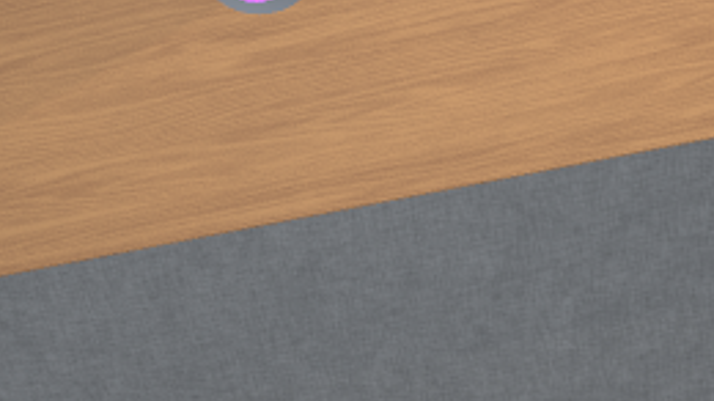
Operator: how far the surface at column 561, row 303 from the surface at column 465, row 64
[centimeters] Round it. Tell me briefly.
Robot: Estimated: 90 centimetres.
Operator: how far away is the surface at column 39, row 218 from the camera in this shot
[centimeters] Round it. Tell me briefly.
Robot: About 56 centimetres.
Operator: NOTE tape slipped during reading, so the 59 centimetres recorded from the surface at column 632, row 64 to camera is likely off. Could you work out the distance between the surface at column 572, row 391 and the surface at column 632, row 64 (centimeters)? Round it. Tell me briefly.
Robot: Approximately 98 centimetres.
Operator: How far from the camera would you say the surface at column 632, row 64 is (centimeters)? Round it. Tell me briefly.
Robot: I'd estimate 55 centimetres.
